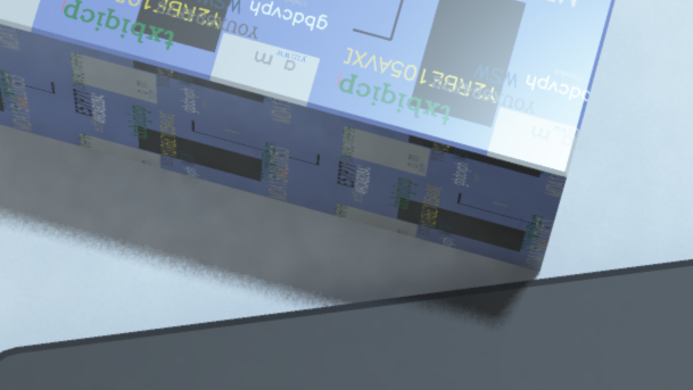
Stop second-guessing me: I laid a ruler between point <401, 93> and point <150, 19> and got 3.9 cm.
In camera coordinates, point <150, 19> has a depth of 62.6 cm.
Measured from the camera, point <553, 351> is 66.2 cm away.
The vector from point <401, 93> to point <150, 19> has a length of 3.9 cm.
